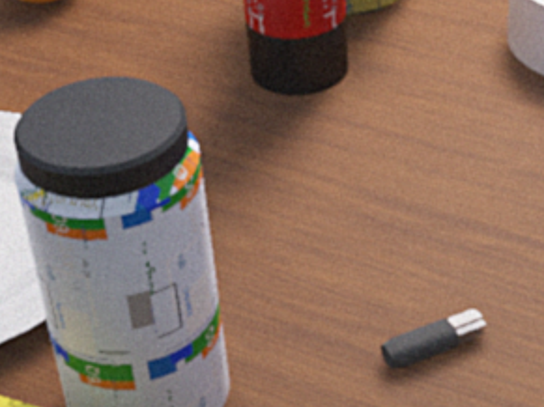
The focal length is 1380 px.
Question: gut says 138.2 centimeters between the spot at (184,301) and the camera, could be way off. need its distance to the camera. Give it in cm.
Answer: 56.4 centimeters

